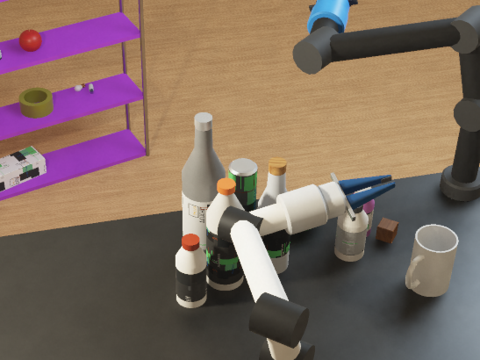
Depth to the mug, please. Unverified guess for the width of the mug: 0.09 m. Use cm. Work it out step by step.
Actual span ≈ 7.1 cm
Endpoints: (412, 255), (453, 265)
Span in pixels = √((453 - 412)² + (265 - 255)²) = 42 px
Focal length ≈ 1010 px
Depth = focal length · actual span / span in pixels = 1010 · 7.1 / 42 = 170.7 cm
